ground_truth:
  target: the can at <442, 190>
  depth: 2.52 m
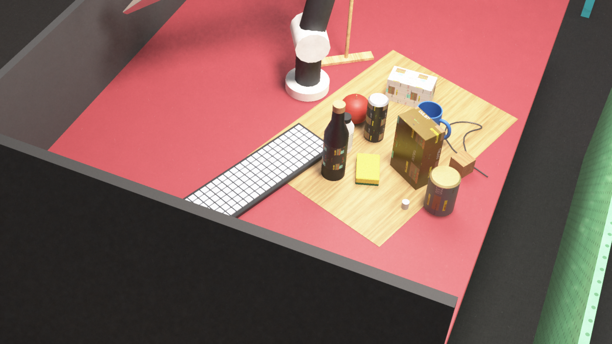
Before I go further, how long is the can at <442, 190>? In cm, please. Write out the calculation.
Distance ≈ 252.0 cm (your figure)
Edge pixels: (435, 216), (447, 166)
Span in pixels = sqrt((447 - 435)^2 + (216 - 166)^2) = 51 px
Focal length ≈ 840 px
Real span = distance * span in pixels / focal length = 252.0 * 51 / 840 = 15.3 cm
